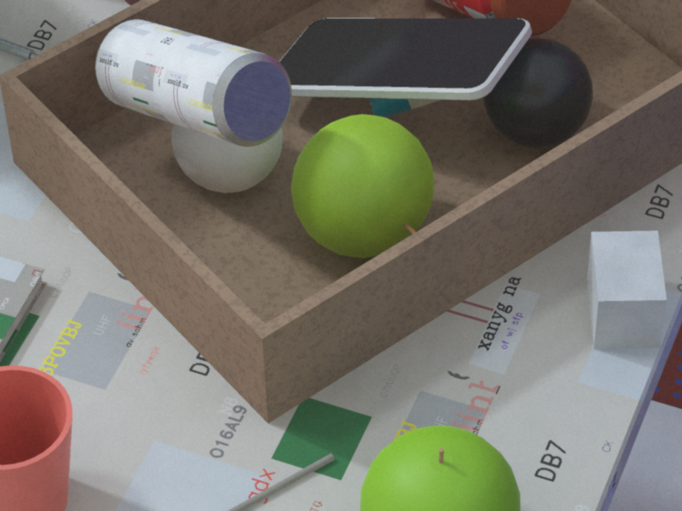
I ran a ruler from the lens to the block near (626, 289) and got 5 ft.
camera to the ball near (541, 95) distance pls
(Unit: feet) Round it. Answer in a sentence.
Relative to the camera, the ball near (541, 95) sits at a depth of 5 ft.
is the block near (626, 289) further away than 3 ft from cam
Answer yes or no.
Yes
